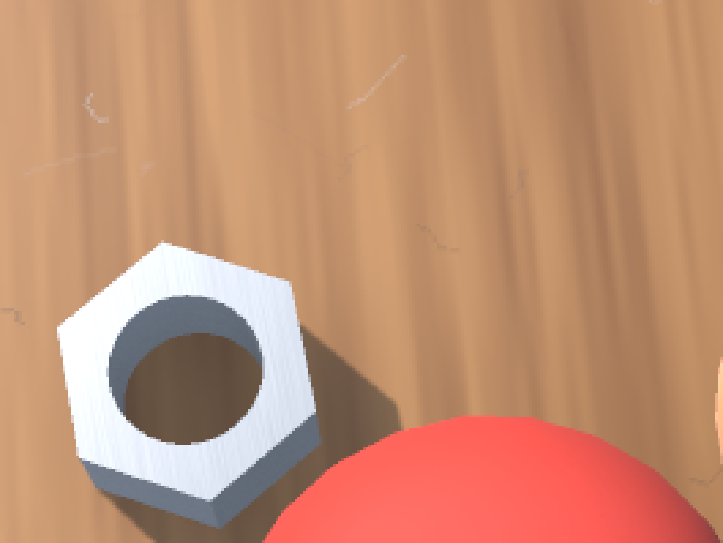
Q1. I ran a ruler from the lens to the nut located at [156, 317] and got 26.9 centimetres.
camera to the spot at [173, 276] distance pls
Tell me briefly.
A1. The spot at [173, 276] is at a depth of 26.5 centimetres.

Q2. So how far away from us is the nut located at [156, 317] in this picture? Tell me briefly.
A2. The nut located at [156, 317] sits 26.9 centimetres from the camera.

